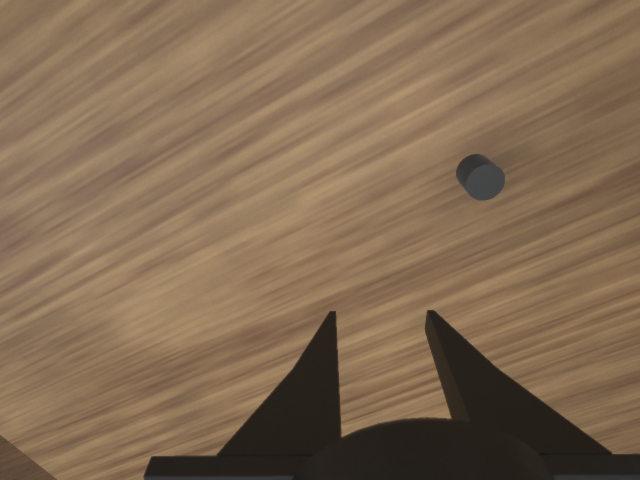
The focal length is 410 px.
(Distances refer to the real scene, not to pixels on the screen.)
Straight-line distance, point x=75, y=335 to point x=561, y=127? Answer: 30.4cm
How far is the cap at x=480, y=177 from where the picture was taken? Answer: 19.1cm
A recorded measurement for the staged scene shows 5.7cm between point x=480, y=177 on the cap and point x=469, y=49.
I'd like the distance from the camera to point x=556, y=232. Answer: 22.2cm
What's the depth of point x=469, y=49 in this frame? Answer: 18.3cm
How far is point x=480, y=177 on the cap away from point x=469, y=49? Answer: 5.7cm
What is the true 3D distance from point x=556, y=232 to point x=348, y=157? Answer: 12.1cm
